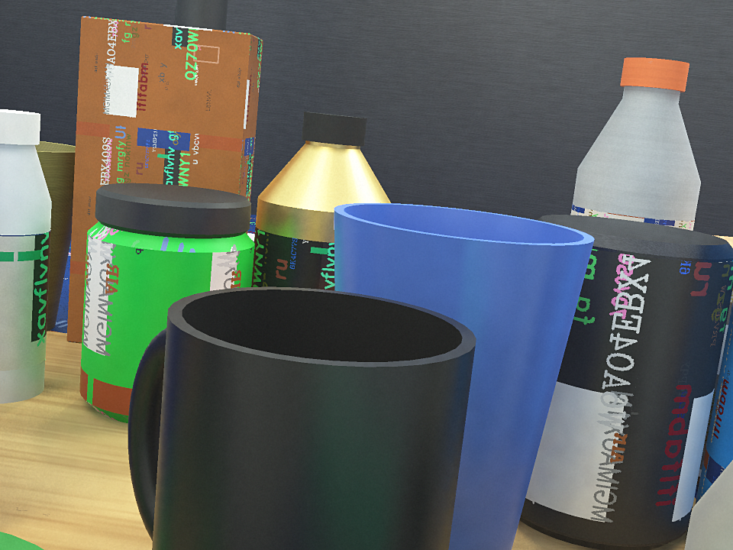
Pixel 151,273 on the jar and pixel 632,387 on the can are 19.2 cm apart.
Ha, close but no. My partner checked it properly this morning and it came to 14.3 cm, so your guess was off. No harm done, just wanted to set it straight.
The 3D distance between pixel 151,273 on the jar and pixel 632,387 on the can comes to 14.3 cm.
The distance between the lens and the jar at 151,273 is 27 cm.
